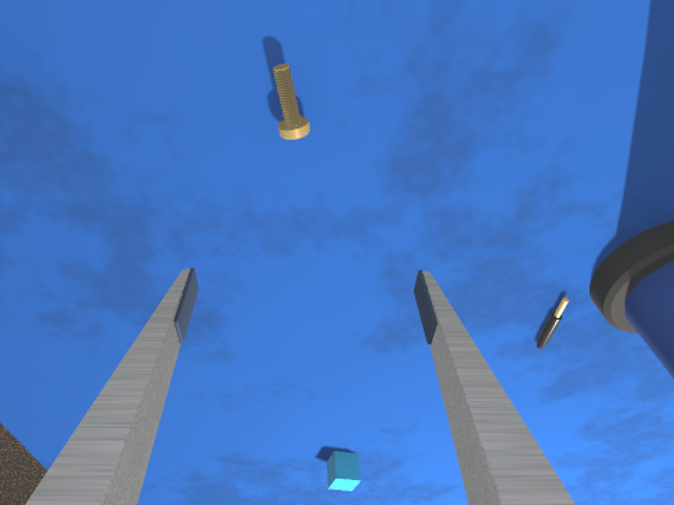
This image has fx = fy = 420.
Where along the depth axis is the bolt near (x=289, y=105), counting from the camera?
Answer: Roughly 188 mm.
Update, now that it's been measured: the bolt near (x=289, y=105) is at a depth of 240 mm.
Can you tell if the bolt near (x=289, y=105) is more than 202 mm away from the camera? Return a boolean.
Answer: True
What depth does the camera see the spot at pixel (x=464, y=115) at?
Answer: Roughly 267 mm.
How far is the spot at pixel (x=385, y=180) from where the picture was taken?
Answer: Roughly 295 mm.
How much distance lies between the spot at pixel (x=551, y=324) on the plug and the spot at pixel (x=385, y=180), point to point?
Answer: Roughly 230 mm.
